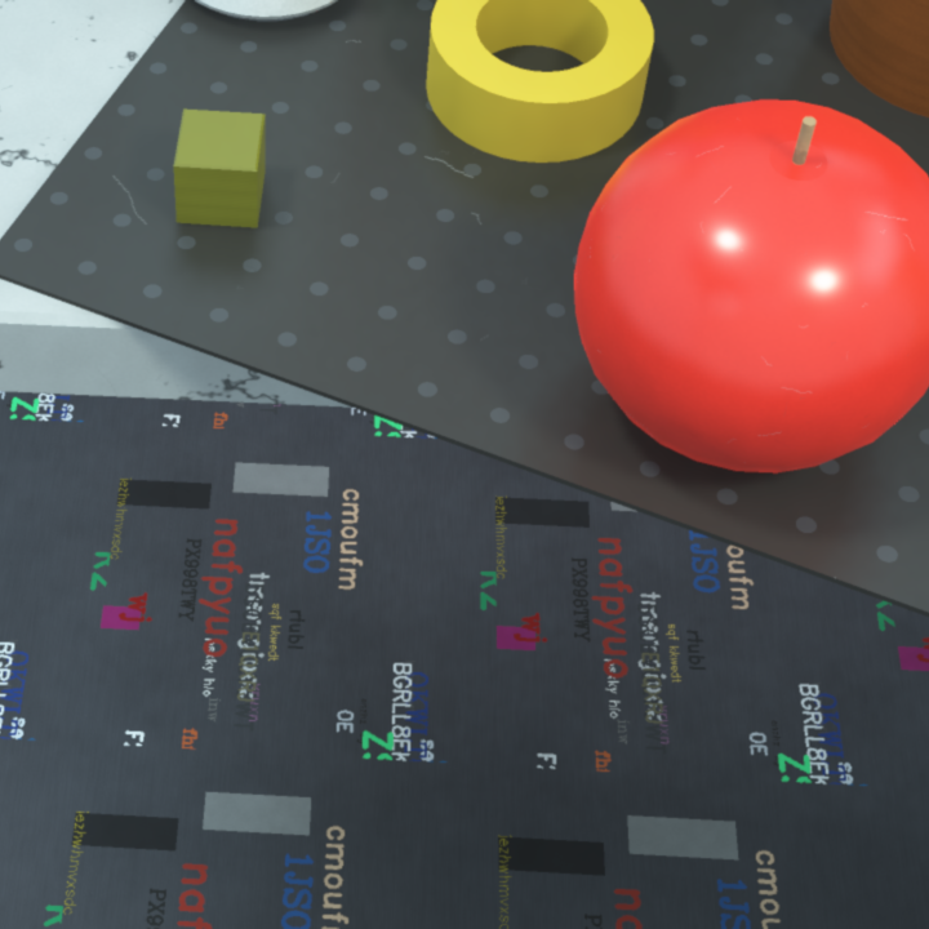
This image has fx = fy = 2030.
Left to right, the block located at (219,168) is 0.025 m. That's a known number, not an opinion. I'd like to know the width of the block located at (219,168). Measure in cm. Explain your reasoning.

Actual size ≈ 2.5 cm (given)
No estimate is needed, so the answer is 2.5 cm.
